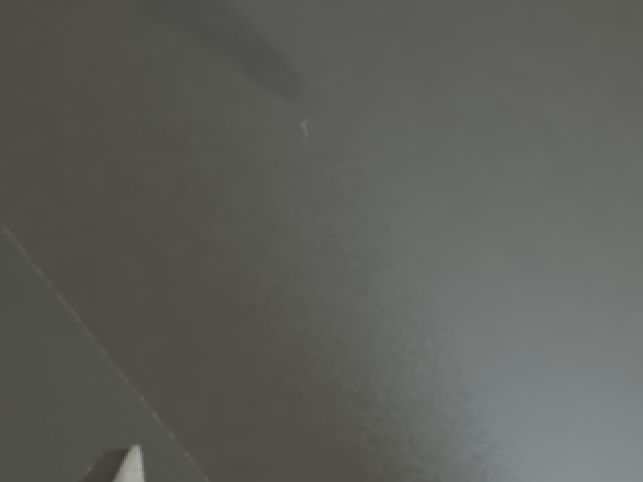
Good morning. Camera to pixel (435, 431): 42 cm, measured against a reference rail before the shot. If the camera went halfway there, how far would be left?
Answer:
That would be 21 cm.
